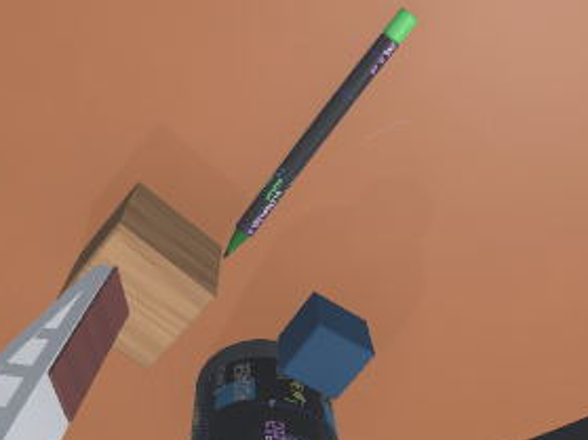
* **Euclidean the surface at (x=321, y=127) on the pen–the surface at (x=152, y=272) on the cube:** 9 cm.
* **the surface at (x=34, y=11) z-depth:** 26 cm.
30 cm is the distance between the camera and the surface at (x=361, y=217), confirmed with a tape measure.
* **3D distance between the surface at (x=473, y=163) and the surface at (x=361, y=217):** 6 cm.
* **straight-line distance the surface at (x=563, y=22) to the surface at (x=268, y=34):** 13 cm.
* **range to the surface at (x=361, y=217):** 30 cm.
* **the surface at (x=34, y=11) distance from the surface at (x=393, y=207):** 18 cm.
